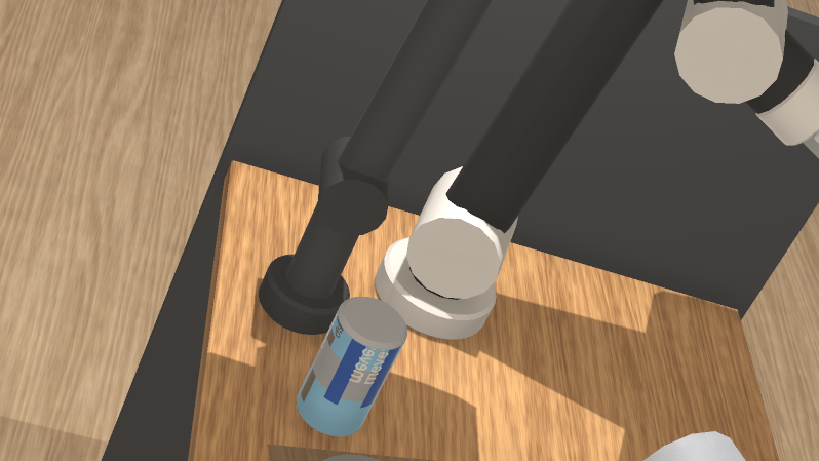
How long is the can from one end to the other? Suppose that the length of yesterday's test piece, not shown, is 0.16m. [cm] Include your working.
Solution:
Distance from the camera: about 145.5 cm
Opposite edges: (318, 431), (383, 302)
Span in pixels = sqrt((383 - 318)^2 + (431 - 302)^2) = 144 px
Focal length: about 1610 px
True span = distance from the camera * span in pixels / focal length = 145.5 * 144 / 1610 = 13.0 cm
